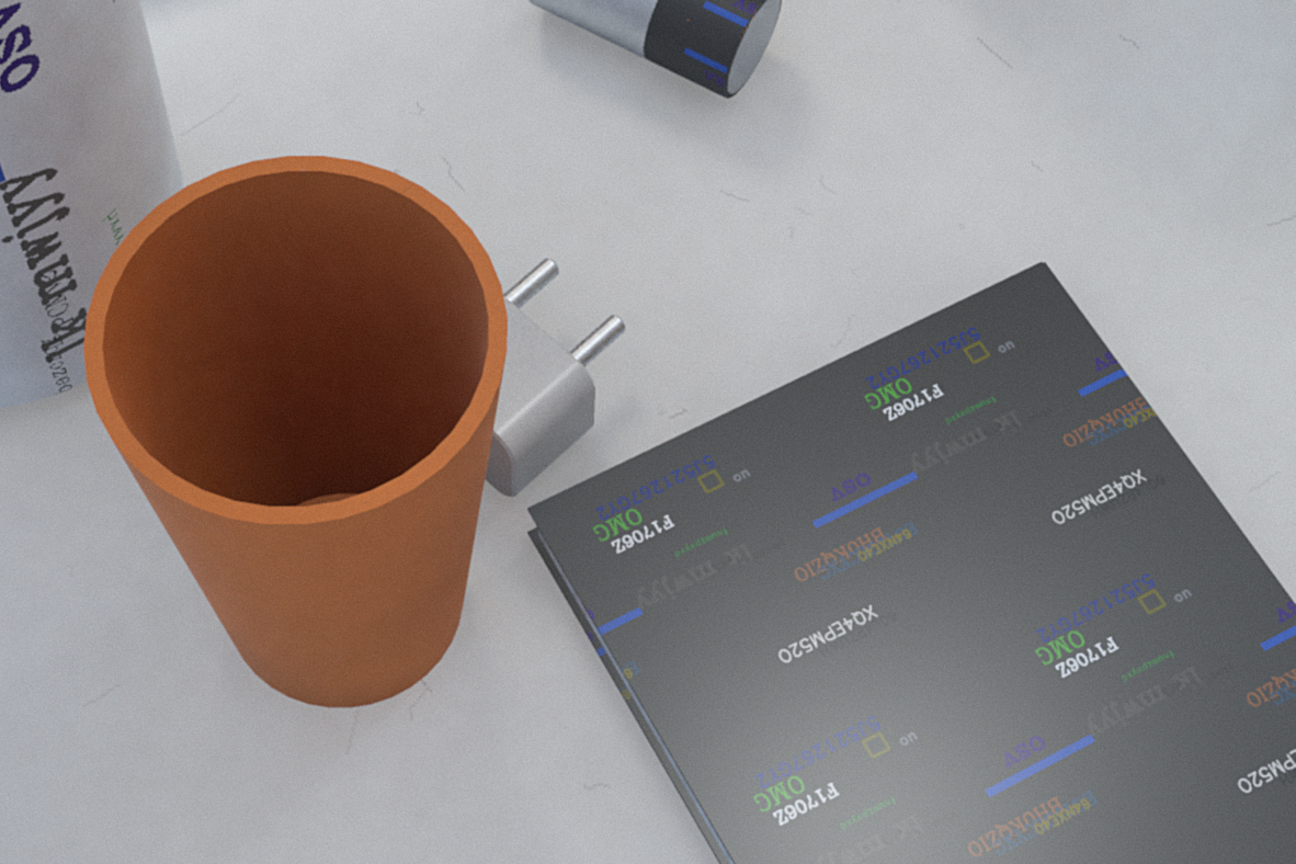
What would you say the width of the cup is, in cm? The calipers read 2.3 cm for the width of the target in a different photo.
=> Close to 6.4 cm.
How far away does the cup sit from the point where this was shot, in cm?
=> I'd estimate 45.1 cm.
